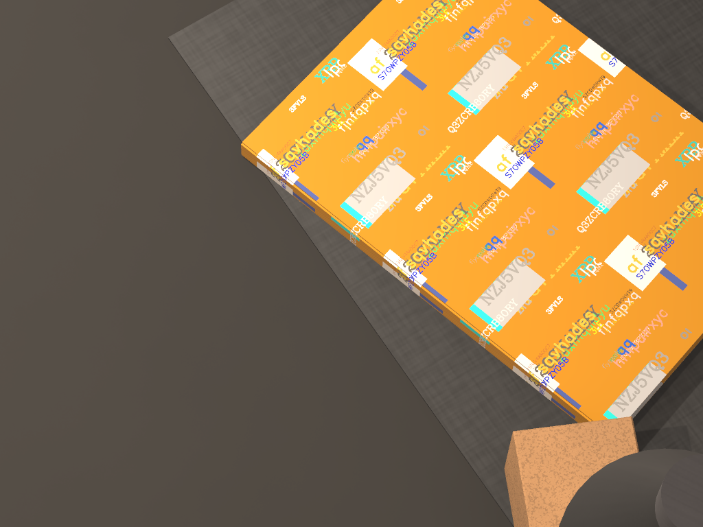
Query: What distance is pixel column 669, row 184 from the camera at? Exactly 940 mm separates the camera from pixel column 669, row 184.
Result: Using the given value, 940 mm.
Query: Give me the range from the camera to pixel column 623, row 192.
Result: Depth: 938 mm.
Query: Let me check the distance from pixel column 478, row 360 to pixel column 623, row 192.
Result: Straight line: 87 mm.
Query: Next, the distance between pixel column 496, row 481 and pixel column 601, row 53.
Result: Straight line: 179 mm.
